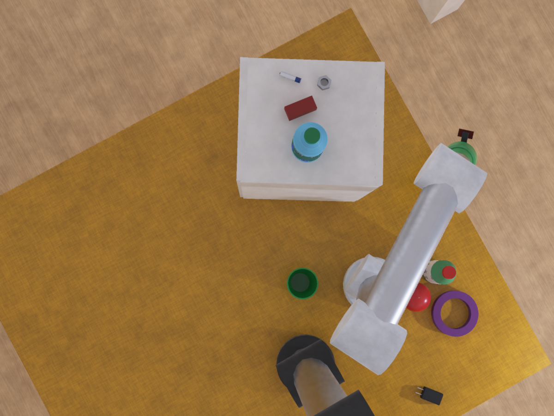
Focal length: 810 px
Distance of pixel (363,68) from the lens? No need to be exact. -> 1.6 m
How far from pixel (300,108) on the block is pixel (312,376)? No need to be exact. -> 0.5 m
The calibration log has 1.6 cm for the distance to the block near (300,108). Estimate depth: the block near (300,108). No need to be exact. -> That 1.6 cm doesn't fit this picture. I'd estimate 1.6 m.
